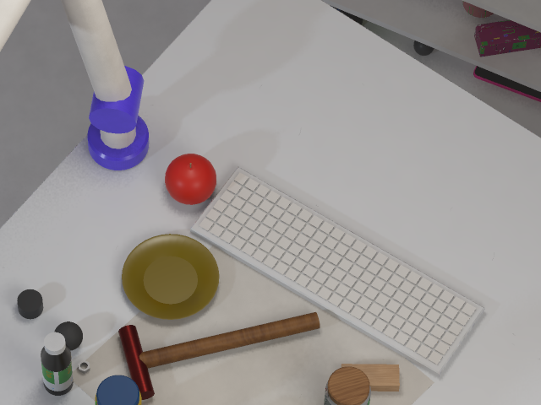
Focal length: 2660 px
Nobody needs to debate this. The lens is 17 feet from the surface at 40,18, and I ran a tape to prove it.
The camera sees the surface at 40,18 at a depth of 17 feet.
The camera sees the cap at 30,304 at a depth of 12 feet.
